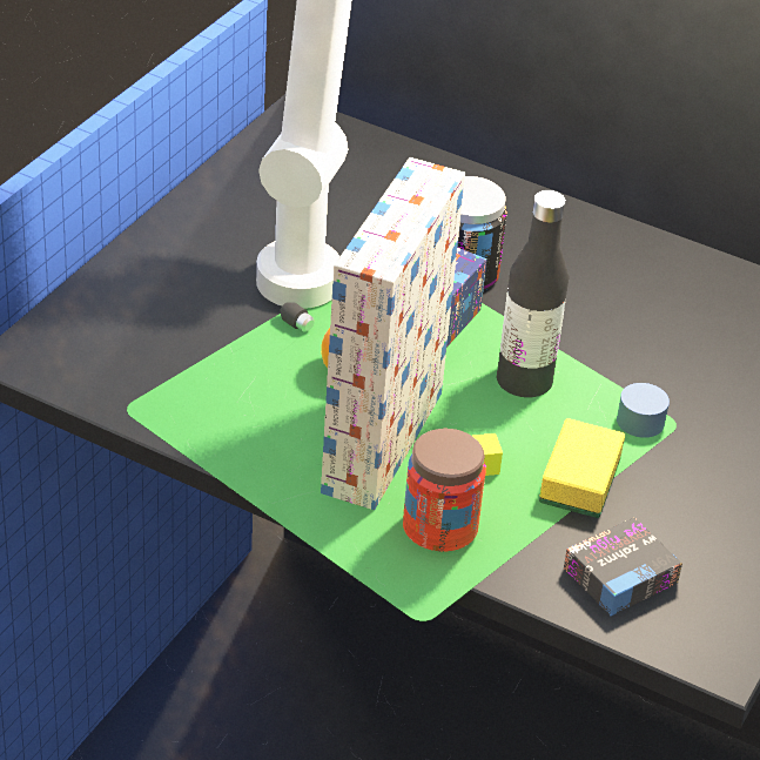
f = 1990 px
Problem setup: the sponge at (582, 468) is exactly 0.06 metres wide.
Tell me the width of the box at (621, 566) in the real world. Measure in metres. 0.08 metres
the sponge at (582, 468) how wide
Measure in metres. 0.06 metres
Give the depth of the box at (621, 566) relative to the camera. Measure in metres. 1.79 metres
